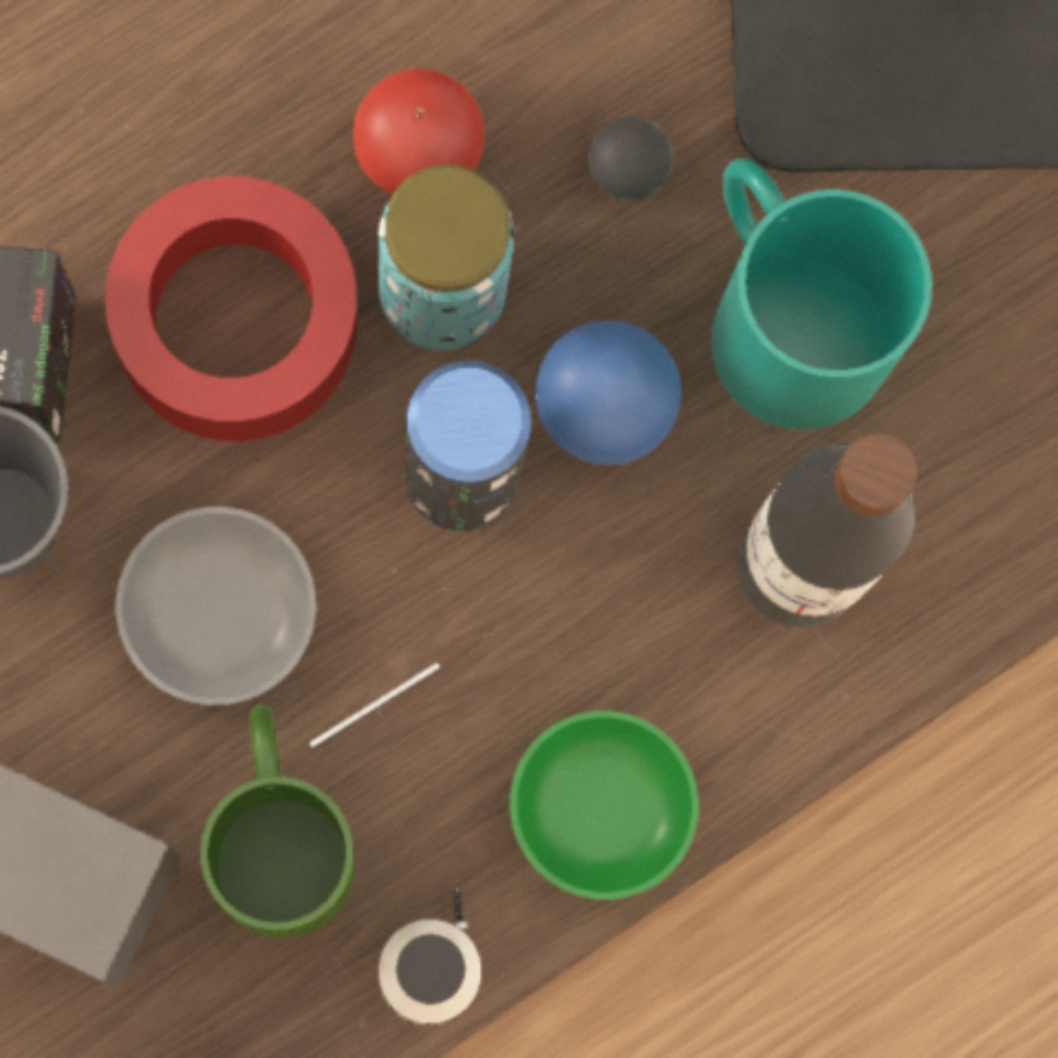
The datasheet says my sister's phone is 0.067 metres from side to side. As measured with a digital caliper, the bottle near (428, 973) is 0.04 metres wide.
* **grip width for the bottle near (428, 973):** 0.04 metres
